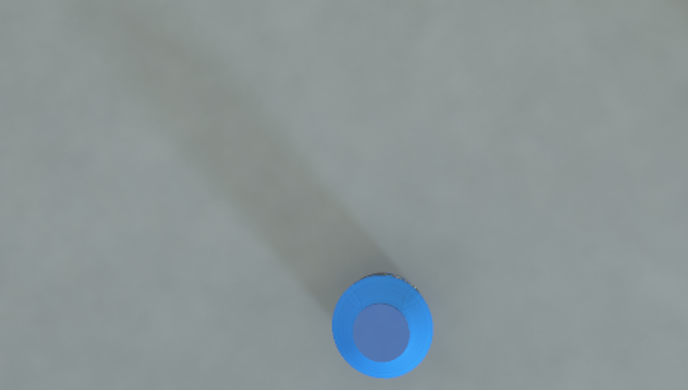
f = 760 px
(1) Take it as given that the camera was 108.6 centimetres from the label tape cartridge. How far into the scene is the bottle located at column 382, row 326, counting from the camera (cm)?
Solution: Roughly 41.5 centimeters.
